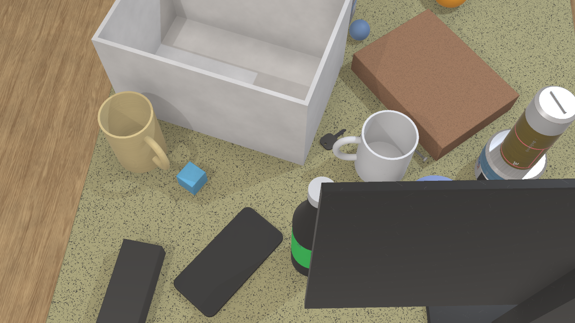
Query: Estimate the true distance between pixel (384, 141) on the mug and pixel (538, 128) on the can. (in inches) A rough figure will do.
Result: 10
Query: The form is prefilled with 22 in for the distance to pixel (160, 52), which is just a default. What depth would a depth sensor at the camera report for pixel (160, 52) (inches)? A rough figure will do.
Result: 39
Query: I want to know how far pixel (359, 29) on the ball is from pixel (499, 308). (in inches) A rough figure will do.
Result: 19
